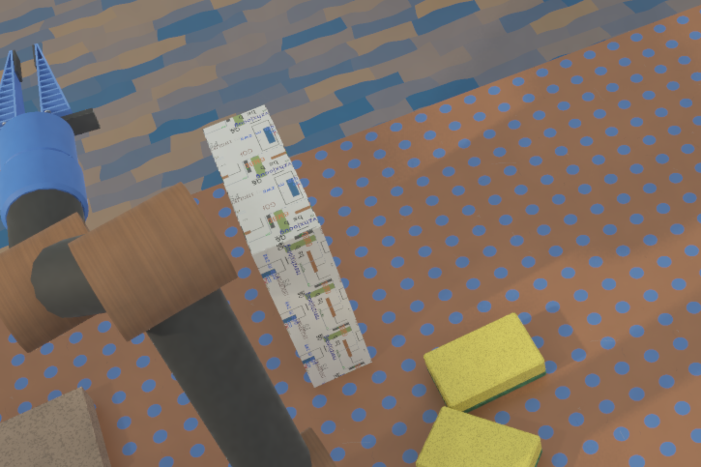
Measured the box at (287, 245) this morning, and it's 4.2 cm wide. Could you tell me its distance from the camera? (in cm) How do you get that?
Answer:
True span = 4.2 cm, as given
Opposite edges: (255, 259), (321, 231)
Span in pixels = √((321 - 255)² + (259 - 231)²) = 72 px
Focal length ≈ 1120 px
Depth = focal length × true span / span in pixels = 1120 × 4.2 / 72 = 65.3 cm
